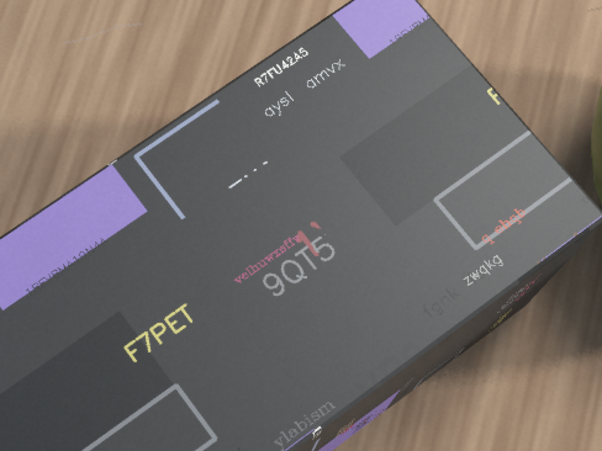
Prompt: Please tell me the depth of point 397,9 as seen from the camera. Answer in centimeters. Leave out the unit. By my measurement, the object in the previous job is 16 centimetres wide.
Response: 26.8

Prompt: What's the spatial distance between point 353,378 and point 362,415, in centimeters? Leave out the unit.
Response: 3.6

